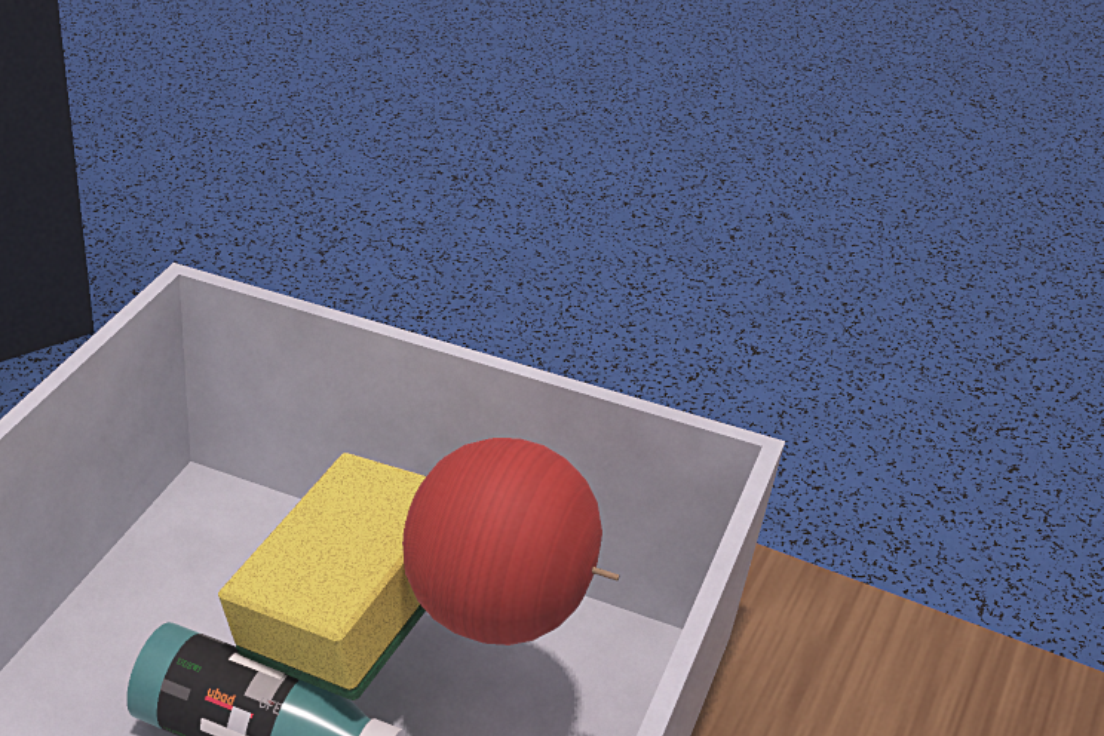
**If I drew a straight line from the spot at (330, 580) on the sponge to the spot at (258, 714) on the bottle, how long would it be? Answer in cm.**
about 6.4 centimeters

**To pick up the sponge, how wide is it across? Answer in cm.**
about 7 centimeters

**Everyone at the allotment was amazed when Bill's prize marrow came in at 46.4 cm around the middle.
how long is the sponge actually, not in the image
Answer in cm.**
about 10.2 centimeters

